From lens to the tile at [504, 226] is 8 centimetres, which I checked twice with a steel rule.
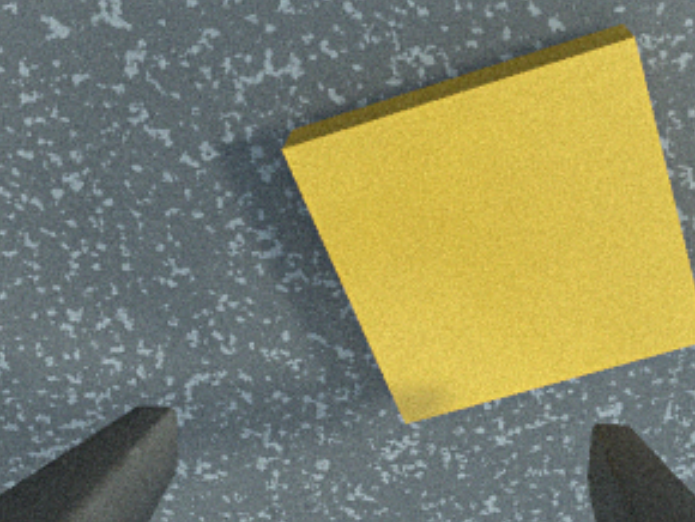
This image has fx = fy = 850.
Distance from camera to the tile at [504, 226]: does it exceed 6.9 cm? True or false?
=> true
